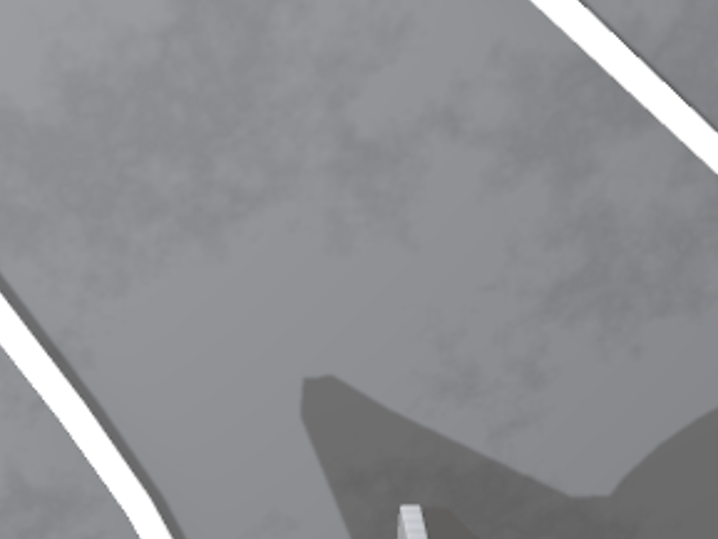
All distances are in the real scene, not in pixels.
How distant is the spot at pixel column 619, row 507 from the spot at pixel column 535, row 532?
1.8 centimetres
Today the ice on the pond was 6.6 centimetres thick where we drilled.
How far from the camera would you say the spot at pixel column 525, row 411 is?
25.4 centimetres
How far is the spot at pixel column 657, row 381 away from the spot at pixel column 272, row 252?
8.2 centimetres
